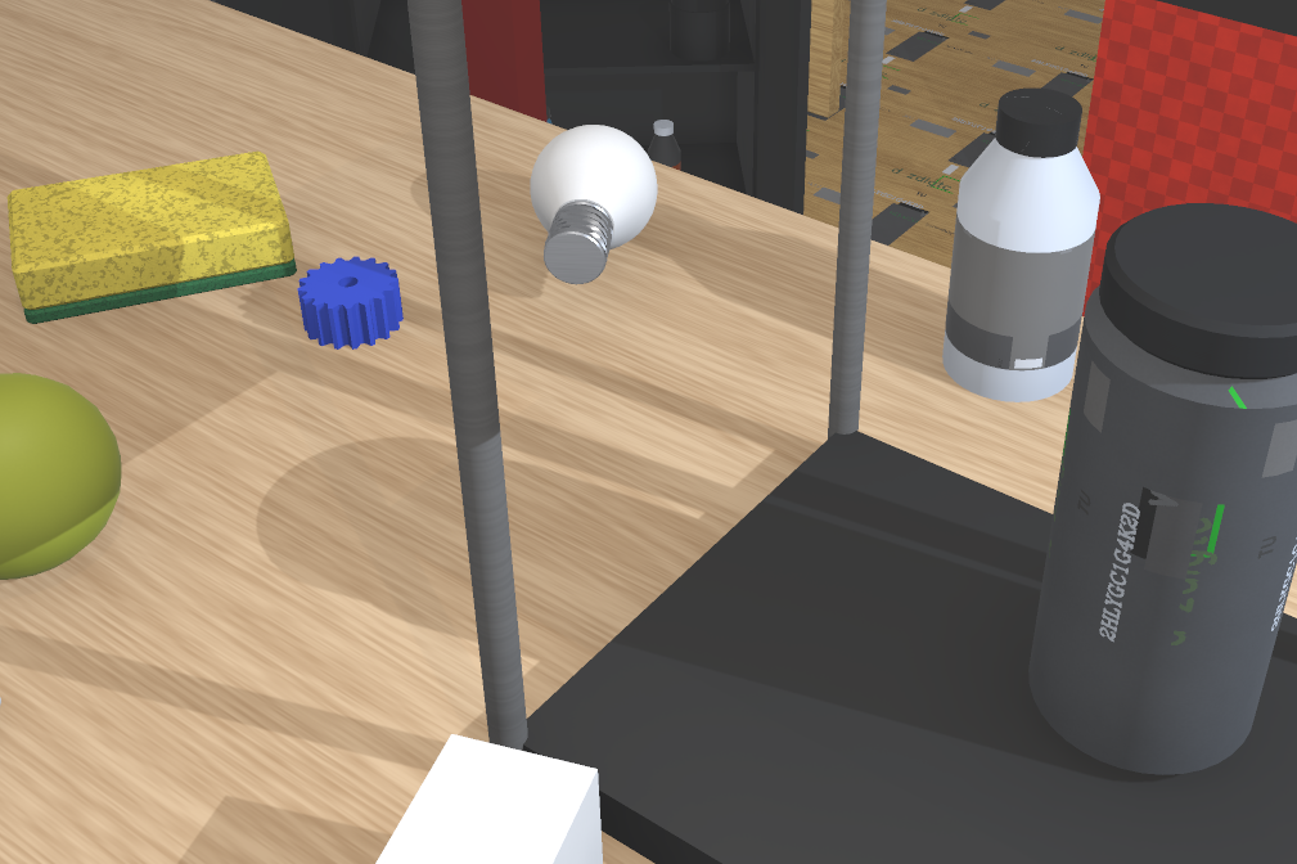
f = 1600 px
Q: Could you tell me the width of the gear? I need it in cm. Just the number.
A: 3.9
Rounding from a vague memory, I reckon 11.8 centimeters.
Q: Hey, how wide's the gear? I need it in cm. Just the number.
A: 3.9
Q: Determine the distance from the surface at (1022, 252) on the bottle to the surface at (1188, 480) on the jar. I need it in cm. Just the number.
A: 20.7
